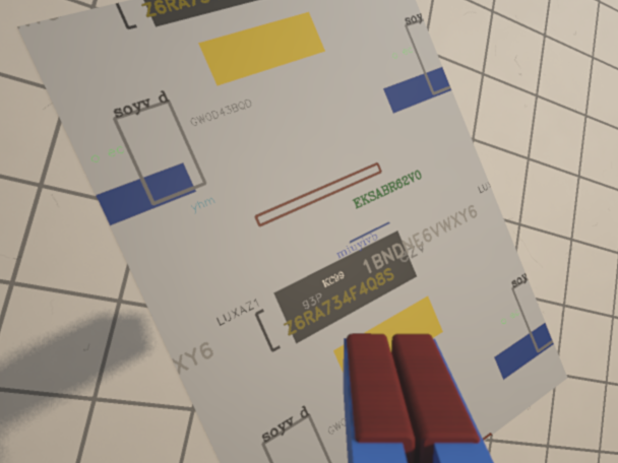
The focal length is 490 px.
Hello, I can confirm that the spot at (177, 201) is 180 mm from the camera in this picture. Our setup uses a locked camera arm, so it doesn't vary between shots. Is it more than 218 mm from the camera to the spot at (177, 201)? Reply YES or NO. NO
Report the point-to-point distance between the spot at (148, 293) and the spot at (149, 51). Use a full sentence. The straight-line distance between the spot at (148, 293) and the spot at (149, 51) is 89 mm.
